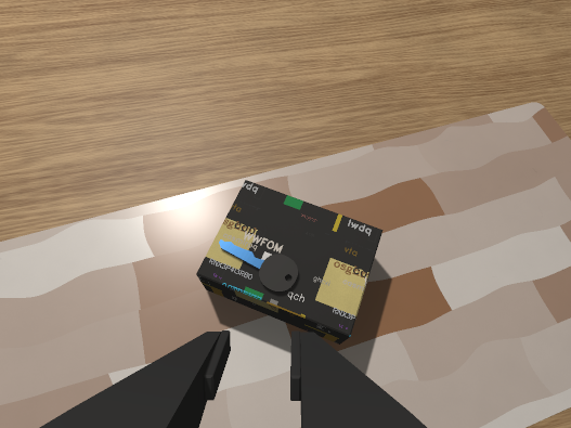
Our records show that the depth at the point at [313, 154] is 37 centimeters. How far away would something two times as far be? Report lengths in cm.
74
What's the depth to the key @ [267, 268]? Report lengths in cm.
26.5
